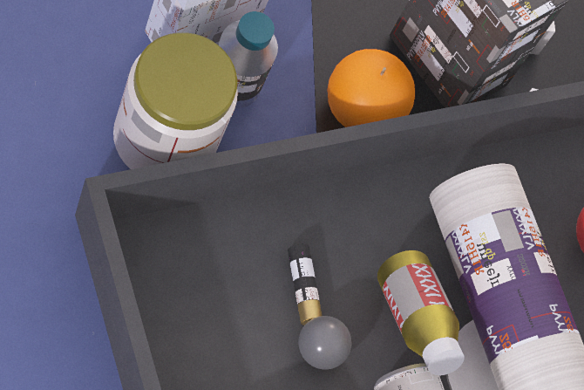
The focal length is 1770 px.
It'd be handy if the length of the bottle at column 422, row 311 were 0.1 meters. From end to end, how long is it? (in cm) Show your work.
Depth ≈ 142.3 cm
Edges: (396, 254), (450, 372)
Apparent size = sqrt((450 - 396)^2 + (372 - 254)^2) = 130 px
Real size = depth * apparent size / focal length = 142.3 * 130 / 1770 = 10.5 cm
